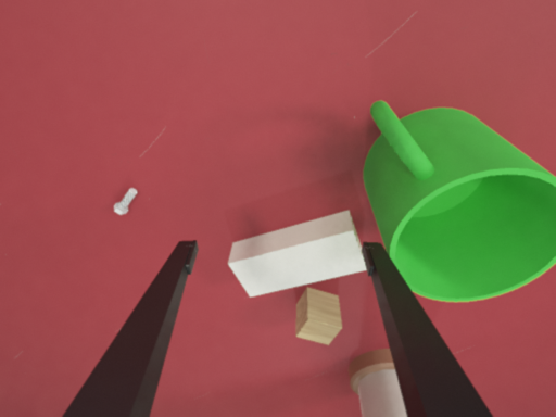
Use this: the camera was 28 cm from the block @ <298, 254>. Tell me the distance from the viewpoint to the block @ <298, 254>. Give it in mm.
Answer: 280 mm.
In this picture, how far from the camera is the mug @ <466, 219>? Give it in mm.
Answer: 255 mm.
